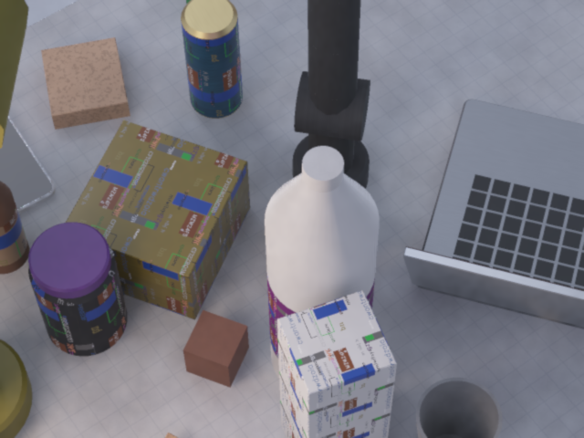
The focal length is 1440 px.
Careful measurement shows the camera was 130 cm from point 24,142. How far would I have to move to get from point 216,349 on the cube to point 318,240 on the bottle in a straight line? Straight line: 21.1 cm.
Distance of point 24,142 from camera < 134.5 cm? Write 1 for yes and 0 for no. 1
